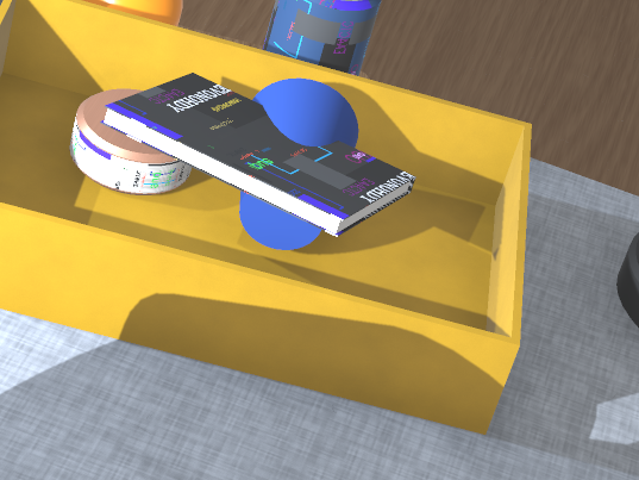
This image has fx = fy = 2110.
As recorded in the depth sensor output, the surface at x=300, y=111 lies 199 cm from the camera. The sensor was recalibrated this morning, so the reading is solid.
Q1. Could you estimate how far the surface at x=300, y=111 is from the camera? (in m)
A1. 1.99

